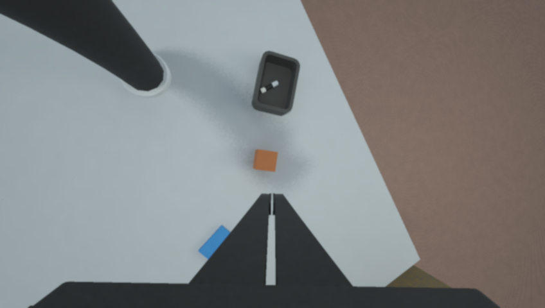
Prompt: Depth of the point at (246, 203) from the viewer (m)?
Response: 0.473

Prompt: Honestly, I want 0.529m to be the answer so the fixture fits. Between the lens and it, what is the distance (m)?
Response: 0.473

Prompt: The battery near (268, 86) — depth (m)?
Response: 0.471

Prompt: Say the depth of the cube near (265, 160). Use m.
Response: 0.439

